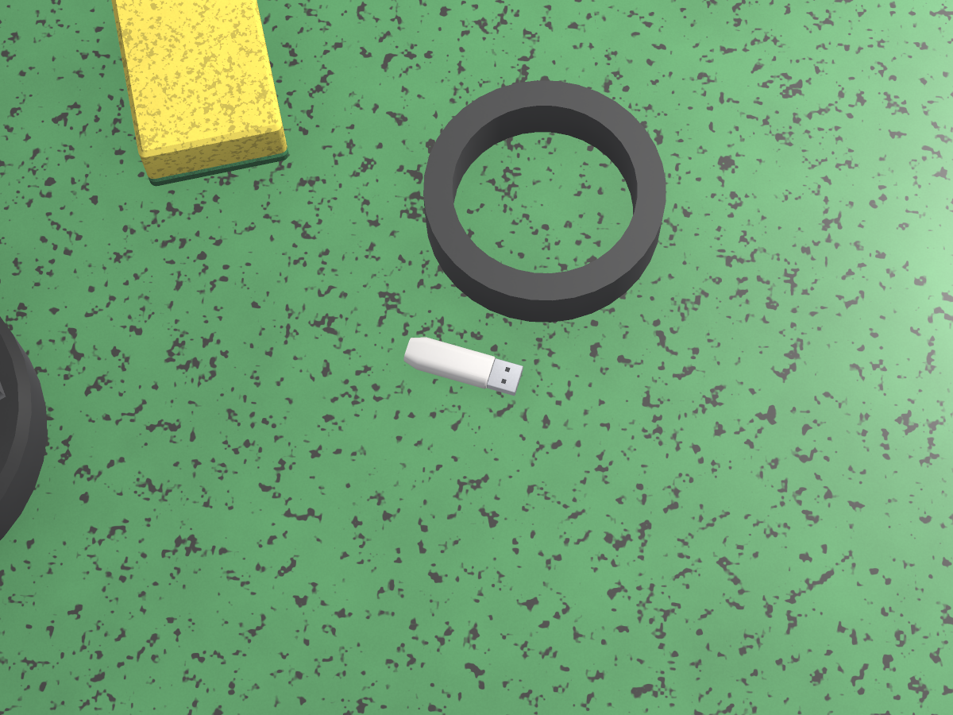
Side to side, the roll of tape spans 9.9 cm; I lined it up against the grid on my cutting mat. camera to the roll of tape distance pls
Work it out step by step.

Physical size = 9.9 cm, as given
Opposite edges: (424, 201), (665, 201)
Apparent size = 665 - 424 = 241 px
Focal length ≈ 1850 px
Distance from the camera = focal length · physical size / apparent size = 1850 · 9.9 / 241 = 76.0 cm
